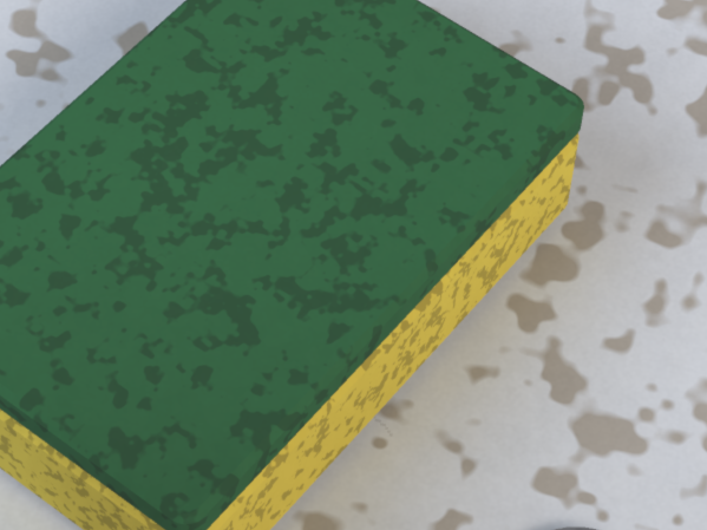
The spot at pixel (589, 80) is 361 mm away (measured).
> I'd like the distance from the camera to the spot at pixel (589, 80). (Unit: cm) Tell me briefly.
It's 36.1cm.
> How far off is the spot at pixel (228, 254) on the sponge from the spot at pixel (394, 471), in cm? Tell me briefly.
Straight line: 4cm.
